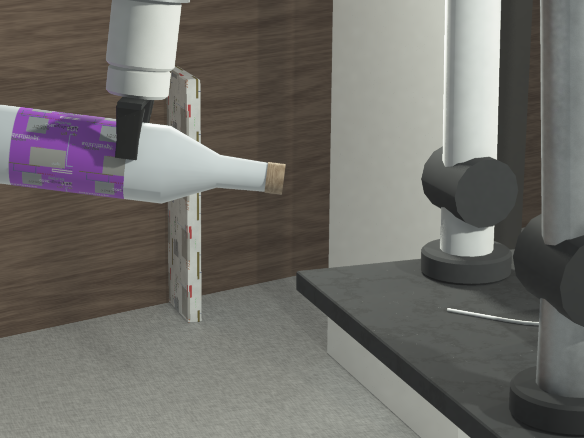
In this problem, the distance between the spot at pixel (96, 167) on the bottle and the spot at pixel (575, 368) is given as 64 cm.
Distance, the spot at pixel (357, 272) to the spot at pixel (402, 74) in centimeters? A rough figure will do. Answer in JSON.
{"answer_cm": 188}

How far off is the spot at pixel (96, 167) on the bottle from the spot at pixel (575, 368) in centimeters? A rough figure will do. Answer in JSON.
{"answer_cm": 64}

